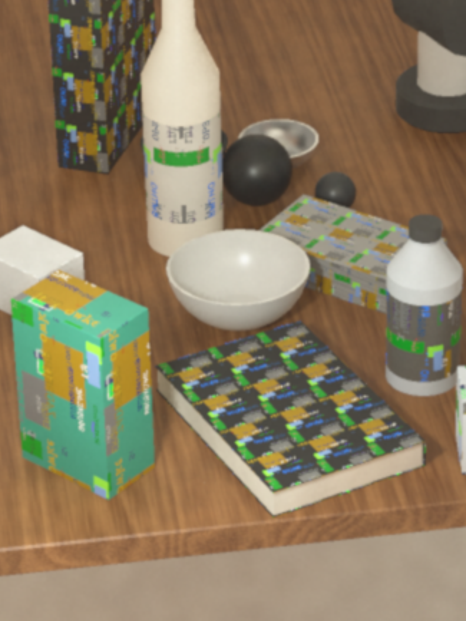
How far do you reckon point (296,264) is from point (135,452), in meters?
0.33
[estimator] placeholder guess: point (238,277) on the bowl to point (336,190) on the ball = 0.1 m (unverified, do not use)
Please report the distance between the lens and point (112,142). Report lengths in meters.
2.92
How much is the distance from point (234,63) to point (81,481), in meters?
0.81
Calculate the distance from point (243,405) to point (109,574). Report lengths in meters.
0.95
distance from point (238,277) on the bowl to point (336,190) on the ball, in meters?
0.16
